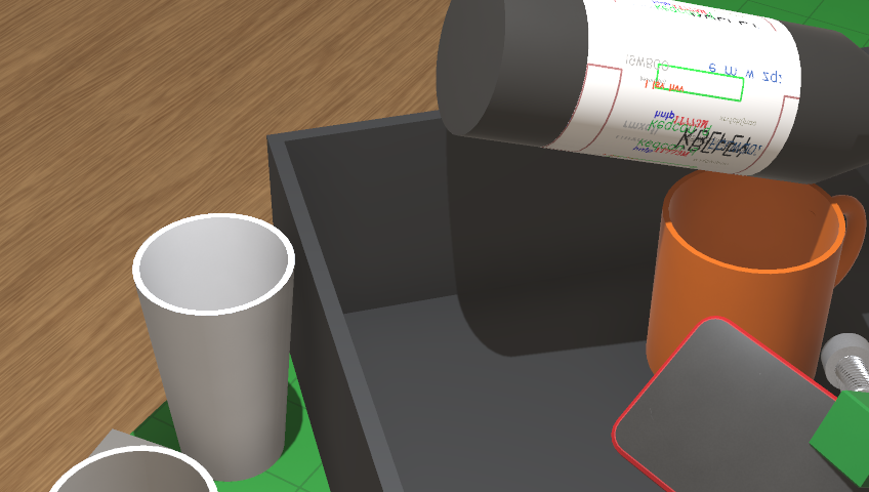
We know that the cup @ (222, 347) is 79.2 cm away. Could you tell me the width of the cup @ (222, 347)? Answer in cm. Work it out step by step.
Distance ≈ 79.2 cm, as given
Endpoints: (157, 364), (290, 328)
Size in the image = √((290 - 157)² + (364 - 328)²) = 138 px
Focal length ≈ 1590 px
Actual size = distance · size in the image / focal length = 79.2 · 138 / 1590 = 6.9 cm
